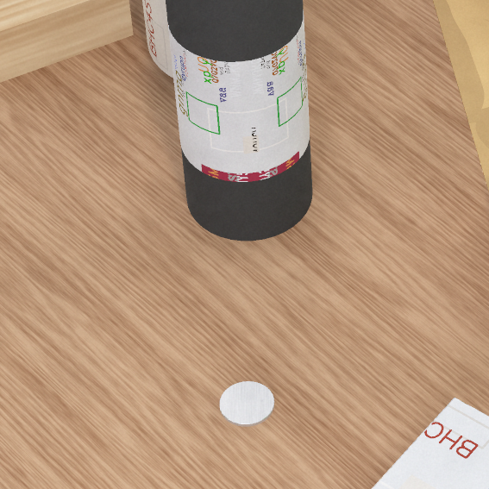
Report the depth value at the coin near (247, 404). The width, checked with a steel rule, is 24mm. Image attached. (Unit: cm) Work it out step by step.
Physical size = 2.4 cm (given)
Endpoints: (219, 404), (274, 404)
Size in pixels = 274 - 219 = 55 px
Focal length: about 2430 px
Depth = focal length * physical size / size in pixels = 2430 * 2.4 / 55 = 106.0 cm
